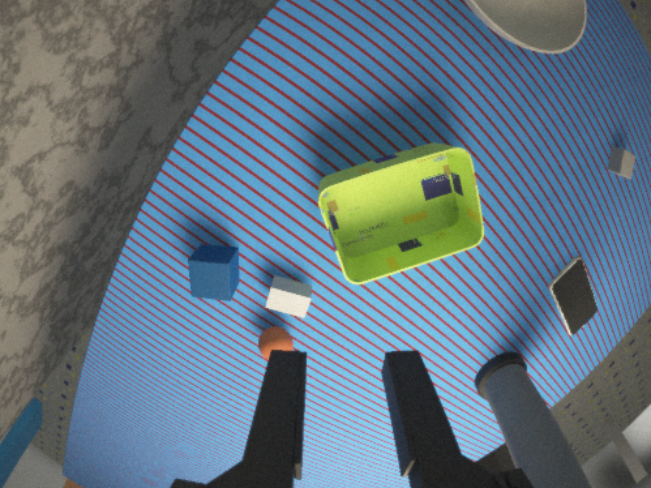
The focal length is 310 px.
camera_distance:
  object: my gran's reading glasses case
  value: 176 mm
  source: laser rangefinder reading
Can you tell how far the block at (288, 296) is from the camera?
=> approximately 328 mm
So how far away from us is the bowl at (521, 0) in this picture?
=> approximately 231 mm
